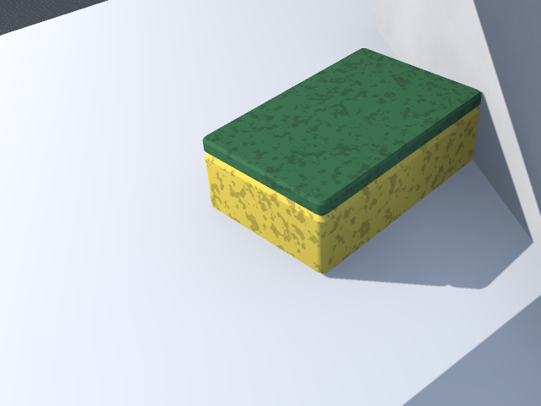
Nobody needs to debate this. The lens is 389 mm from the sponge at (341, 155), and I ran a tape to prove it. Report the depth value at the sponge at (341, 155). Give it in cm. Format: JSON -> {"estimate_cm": 38.9}
